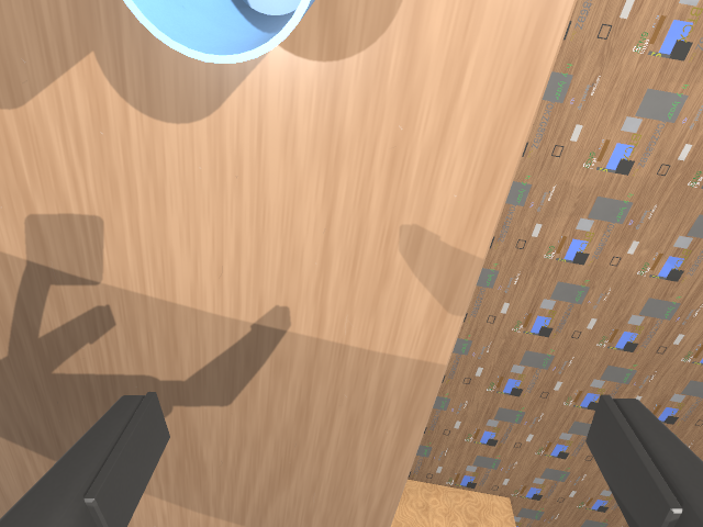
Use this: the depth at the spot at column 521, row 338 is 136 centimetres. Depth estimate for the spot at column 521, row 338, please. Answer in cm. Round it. 136 centimetres.
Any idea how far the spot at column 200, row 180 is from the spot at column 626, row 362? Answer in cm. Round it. 147 centimetres.
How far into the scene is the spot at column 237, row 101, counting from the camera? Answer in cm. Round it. 27 centimetres.
